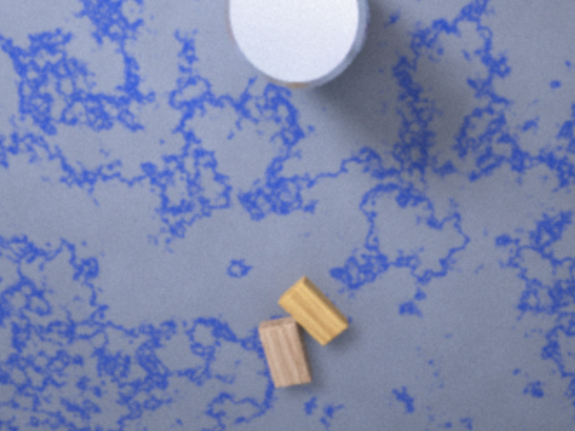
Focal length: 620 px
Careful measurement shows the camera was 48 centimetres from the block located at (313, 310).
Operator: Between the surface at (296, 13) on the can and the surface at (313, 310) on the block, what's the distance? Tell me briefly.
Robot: It comes to 23.3 centimetres.
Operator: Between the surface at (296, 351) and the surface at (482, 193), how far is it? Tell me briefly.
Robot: I get 19.2 centimetres.
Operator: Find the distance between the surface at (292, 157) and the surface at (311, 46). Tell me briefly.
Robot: It comes to 14 centimetres.
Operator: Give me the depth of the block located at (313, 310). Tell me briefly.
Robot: 48 centimetres.
